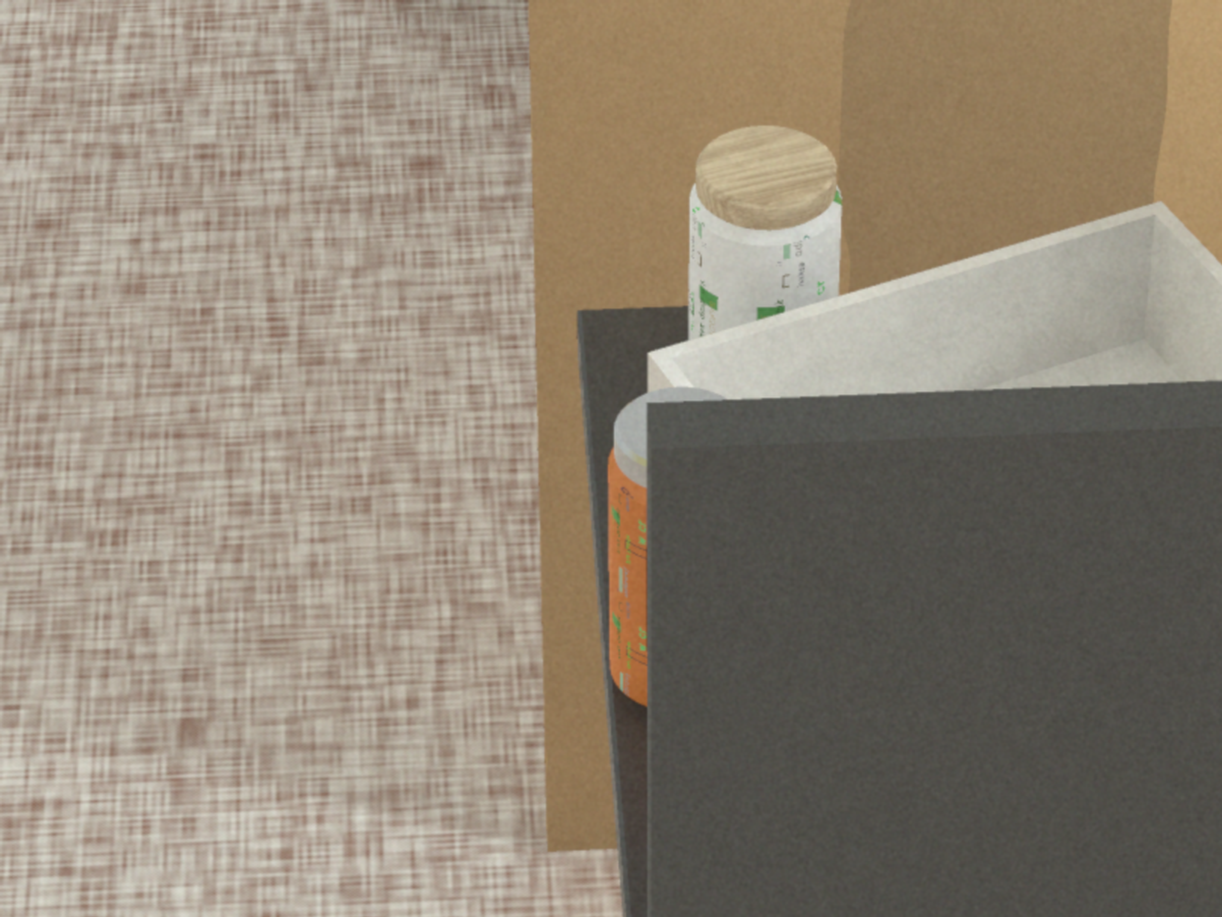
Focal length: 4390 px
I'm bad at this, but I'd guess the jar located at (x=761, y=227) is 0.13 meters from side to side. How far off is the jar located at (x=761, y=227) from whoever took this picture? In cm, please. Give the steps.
True span: about 6.7 cm
Opposite edges: (689, 232), (839, 234)
Span in the image = sqrt((839 - 689)^2 + (234 - 232)^2) = 150 px
Distance = focal length * true span / span in the image = 4390 * 6.7 / 150 = 196.1 cm
